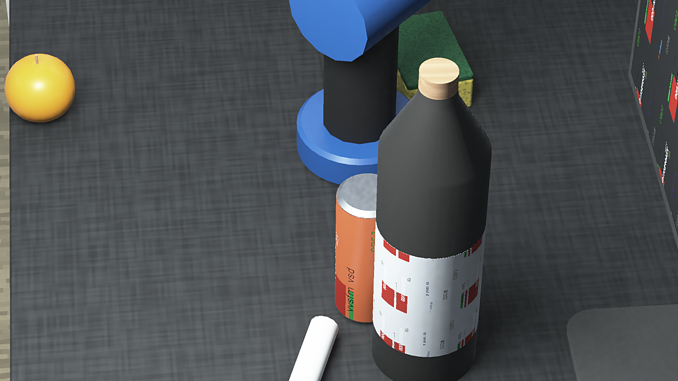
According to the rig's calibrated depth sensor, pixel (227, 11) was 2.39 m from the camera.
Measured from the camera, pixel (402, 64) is 2.26 m away.
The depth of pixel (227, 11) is 2.39 m.
